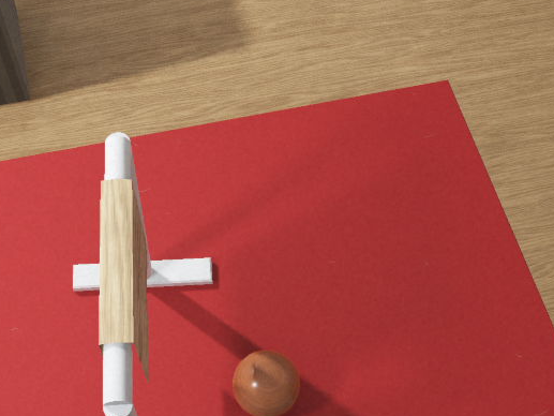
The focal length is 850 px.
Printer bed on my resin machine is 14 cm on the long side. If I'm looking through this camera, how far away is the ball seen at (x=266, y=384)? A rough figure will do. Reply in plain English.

Approximately 87 cm.

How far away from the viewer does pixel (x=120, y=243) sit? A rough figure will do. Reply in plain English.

Somewhere near 68 cm.

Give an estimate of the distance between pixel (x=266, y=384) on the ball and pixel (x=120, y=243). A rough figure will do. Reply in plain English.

approx 27 cm

